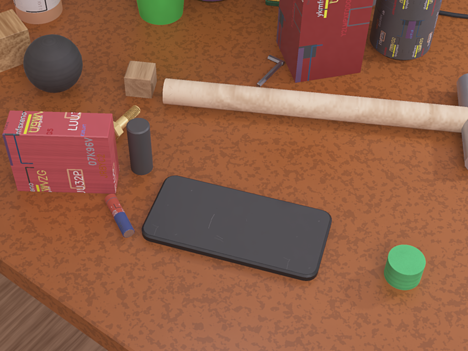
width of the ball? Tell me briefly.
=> I'd estimate 0.06 meters.
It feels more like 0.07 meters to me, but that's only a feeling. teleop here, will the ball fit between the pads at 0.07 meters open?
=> yes
